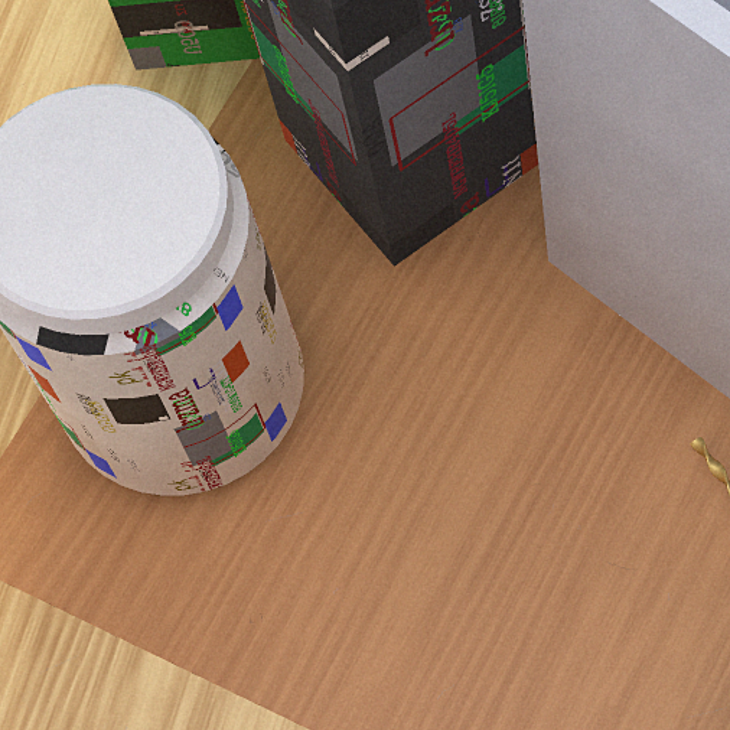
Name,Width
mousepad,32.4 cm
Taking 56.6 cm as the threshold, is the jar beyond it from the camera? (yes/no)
yes

